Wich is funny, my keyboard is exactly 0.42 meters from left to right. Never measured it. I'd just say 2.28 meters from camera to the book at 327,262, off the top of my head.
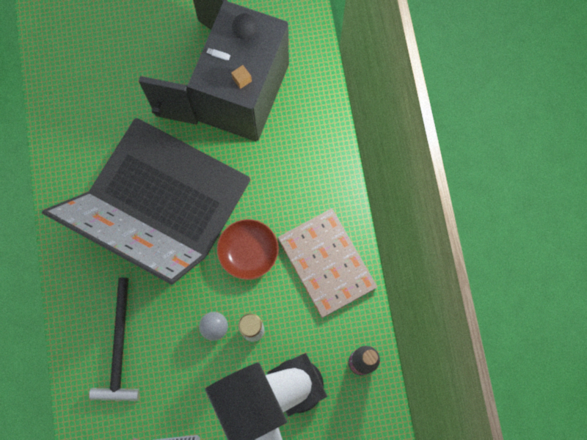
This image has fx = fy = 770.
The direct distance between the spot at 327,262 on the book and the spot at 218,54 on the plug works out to 0.55 meters.
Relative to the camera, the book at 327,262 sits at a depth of 1.83 meters.
